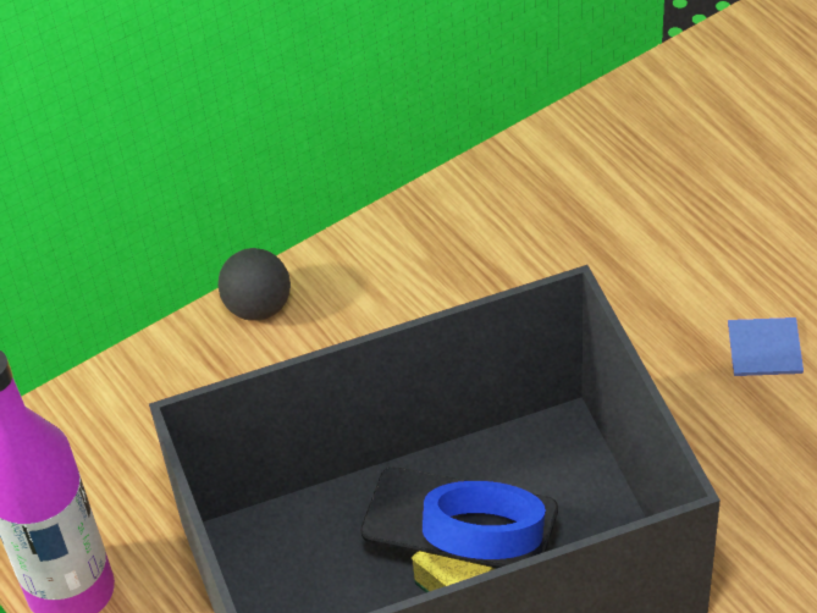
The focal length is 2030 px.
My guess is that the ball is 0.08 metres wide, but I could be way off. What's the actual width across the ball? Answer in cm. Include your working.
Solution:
Distance from the camera ≈ 184.8 cm
Edge pixels: (217, 284), (290, 284)
Size in pixels = 290 - 217 = 73 px
True size = distance from the camera · size in pixels / focal length = 184.8 · 73 / 2030 = 6.6 cm
